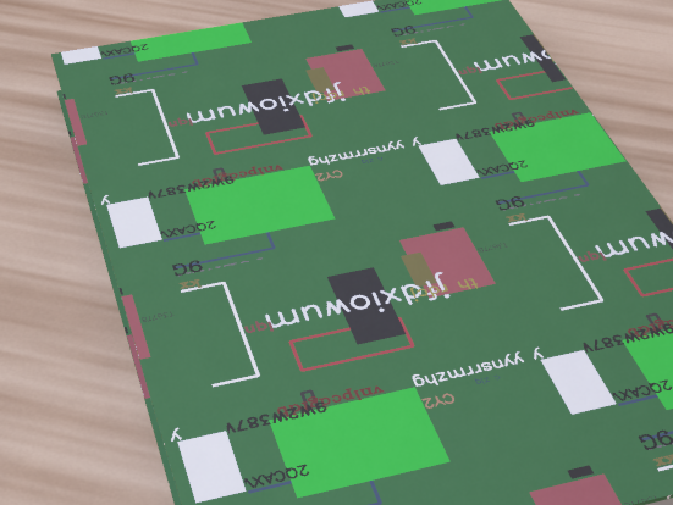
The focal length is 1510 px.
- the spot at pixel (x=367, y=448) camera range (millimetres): 289
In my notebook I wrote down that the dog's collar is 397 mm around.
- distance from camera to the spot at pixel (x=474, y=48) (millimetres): 393
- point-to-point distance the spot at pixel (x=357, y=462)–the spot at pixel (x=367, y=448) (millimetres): 4
